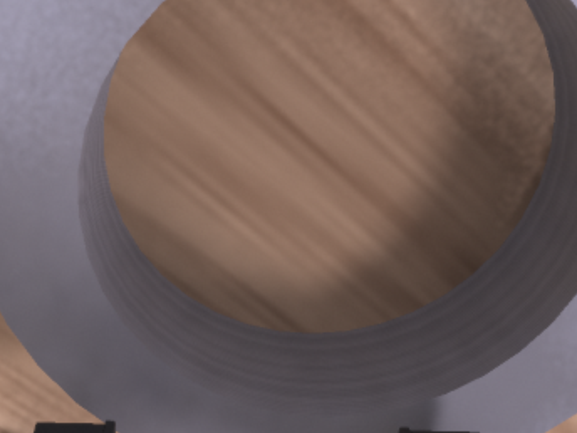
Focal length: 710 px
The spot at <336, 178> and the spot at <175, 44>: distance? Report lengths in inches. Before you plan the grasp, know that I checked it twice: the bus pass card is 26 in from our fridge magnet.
1.4 in
